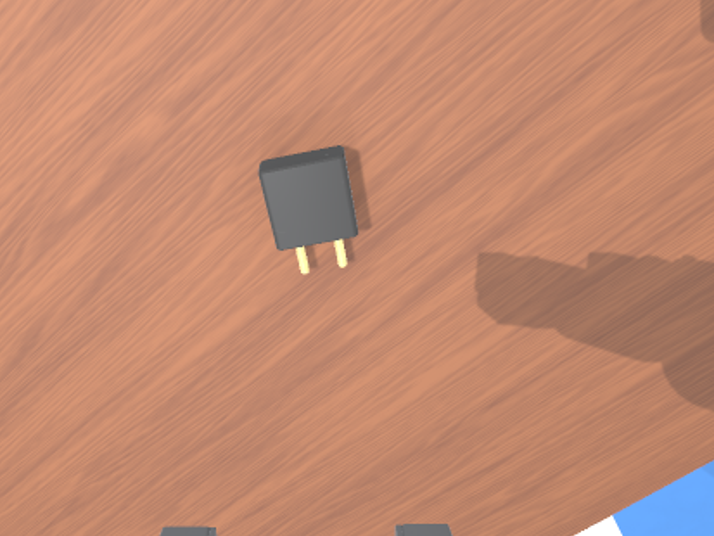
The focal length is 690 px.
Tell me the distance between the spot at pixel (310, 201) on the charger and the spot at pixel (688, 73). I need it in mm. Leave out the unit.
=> 176
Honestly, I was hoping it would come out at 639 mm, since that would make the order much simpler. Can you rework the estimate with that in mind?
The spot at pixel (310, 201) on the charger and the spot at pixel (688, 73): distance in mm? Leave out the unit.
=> 176
